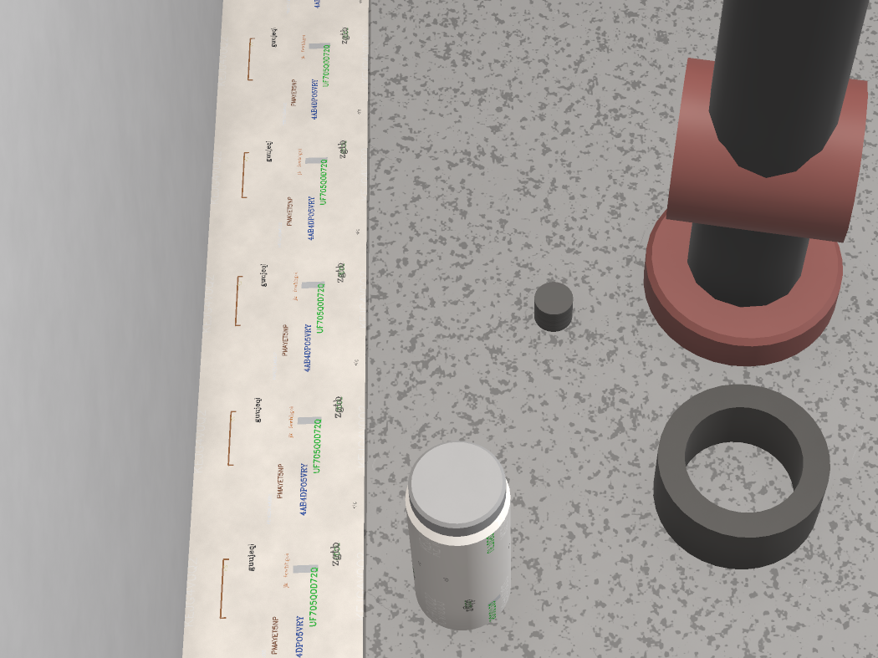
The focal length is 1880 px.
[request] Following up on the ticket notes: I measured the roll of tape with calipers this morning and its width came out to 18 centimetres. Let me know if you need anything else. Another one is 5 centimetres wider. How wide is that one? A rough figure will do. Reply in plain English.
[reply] Going by the figure you gave, it's 23 centimetres.
